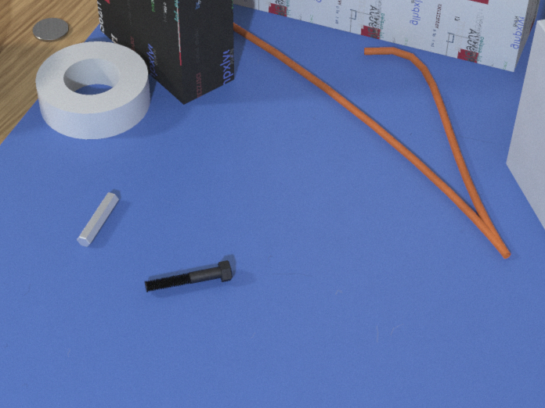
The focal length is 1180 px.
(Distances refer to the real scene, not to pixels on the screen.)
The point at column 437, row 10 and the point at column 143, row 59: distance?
17.2 cm.
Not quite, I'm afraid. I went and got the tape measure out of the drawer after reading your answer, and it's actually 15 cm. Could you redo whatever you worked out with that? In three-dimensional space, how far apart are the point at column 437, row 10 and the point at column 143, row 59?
15 cm.
